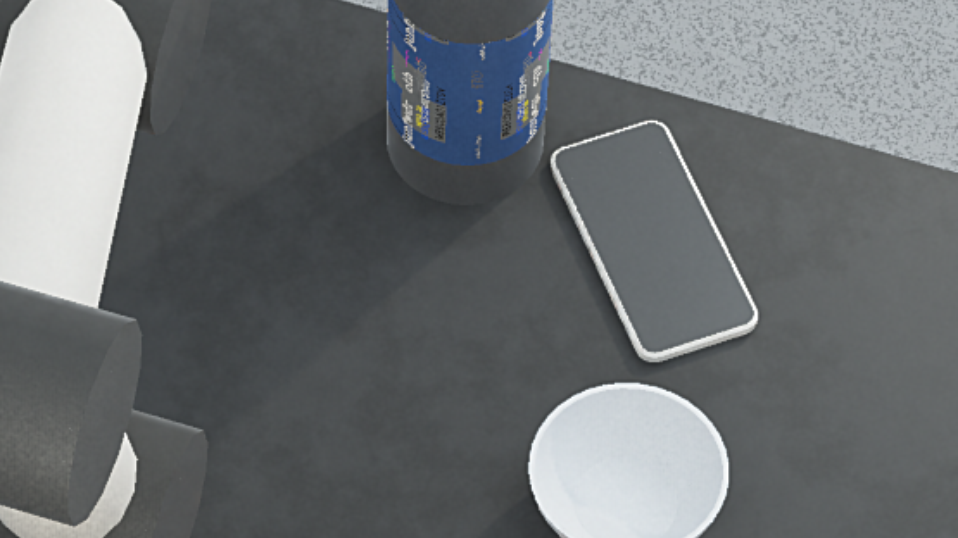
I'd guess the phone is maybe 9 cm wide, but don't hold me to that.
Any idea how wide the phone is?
Roughly 7 cm
